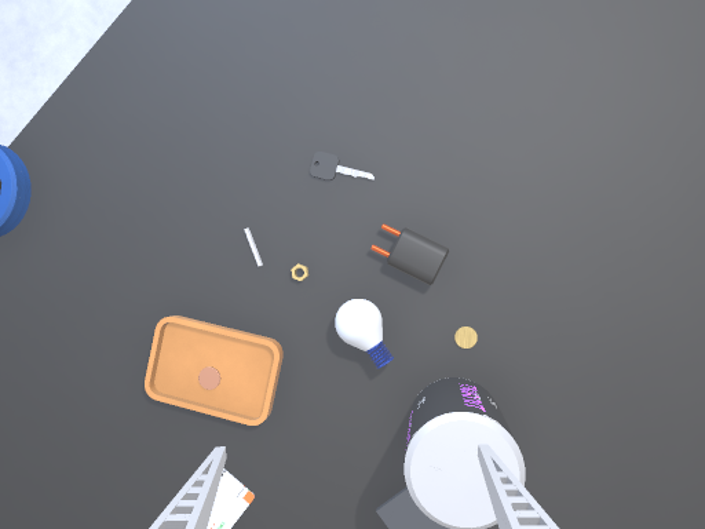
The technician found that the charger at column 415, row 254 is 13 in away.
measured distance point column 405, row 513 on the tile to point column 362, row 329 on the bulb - 5 in
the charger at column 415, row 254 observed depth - 13 in
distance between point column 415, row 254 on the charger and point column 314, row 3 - 7.3 in
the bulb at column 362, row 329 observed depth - 12.7 in
